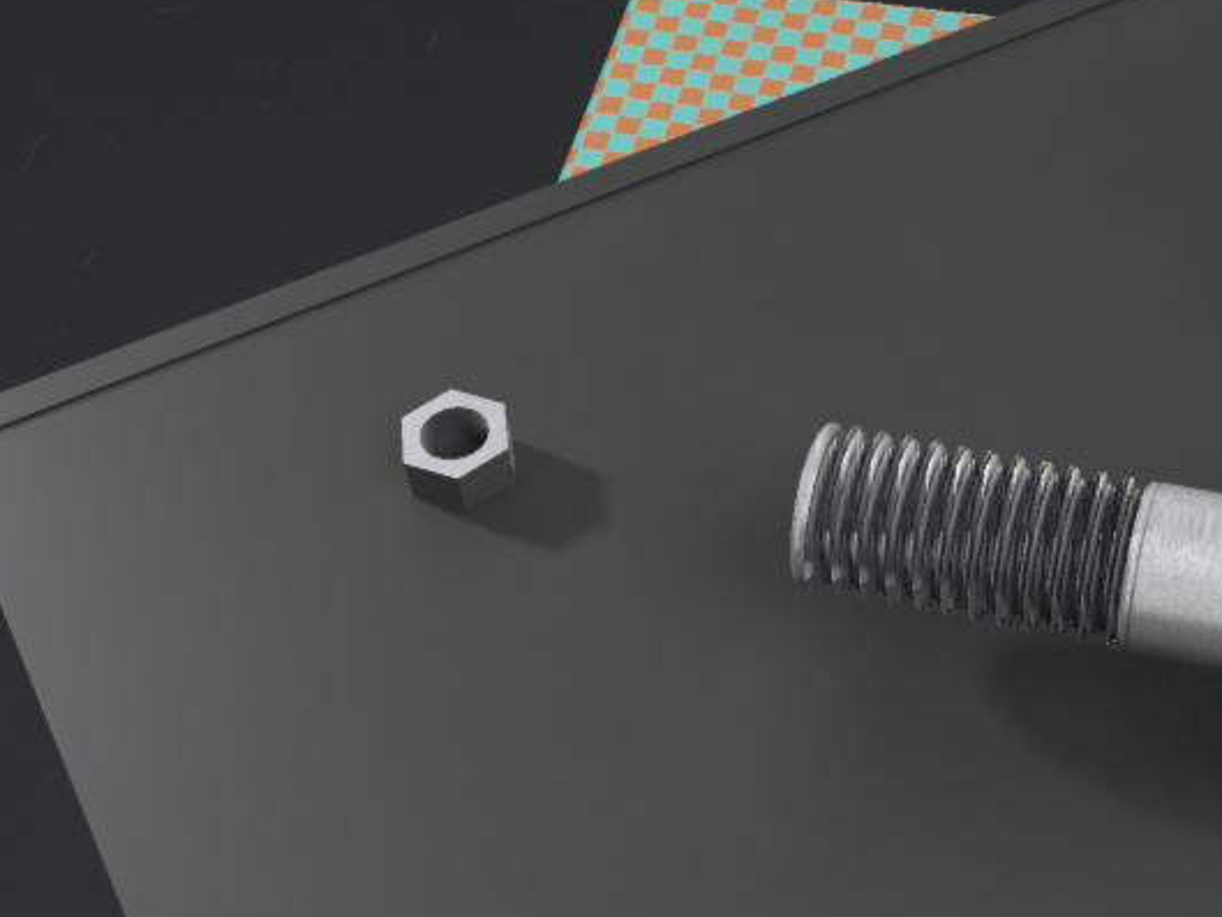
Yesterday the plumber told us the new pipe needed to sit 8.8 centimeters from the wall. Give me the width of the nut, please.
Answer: 1.3 centimeters, roughly.
